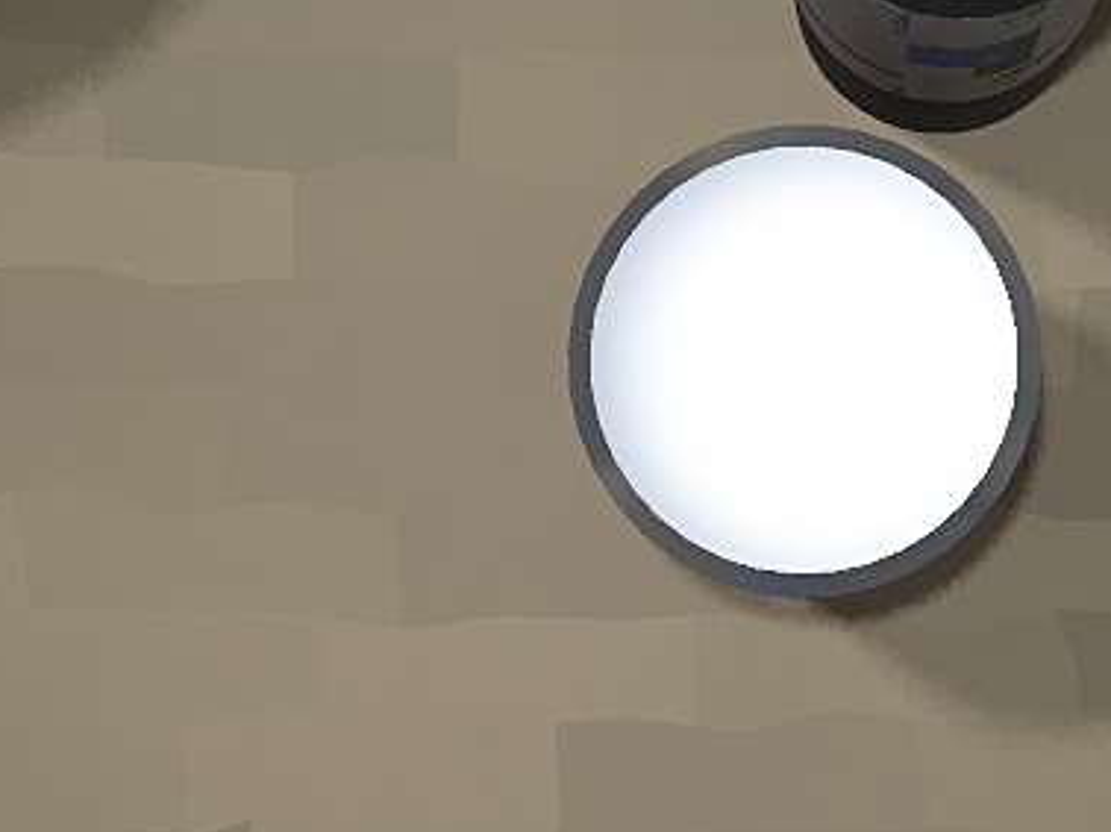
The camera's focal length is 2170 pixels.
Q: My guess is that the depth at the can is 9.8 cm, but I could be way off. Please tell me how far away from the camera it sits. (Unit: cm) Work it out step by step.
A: Actual size ~ 7.3 cm
Edge pixels: (568, 360), (1038, 360)
Size in pixels = 1038 - 568 = 470 px
Depth = focal length * actual size / size in pixels = 2170 * 7.3 / 470 = 33.7 cm
